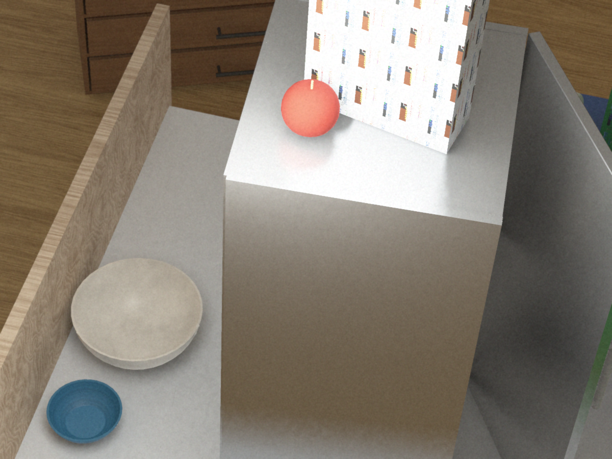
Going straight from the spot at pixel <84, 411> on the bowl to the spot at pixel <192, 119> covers 0.58 meters.
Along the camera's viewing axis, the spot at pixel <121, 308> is 2.3 meters out.
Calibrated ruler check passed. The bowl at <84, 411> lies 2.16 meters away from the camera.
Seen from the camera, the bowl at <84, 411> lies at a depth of 2.16 meters.
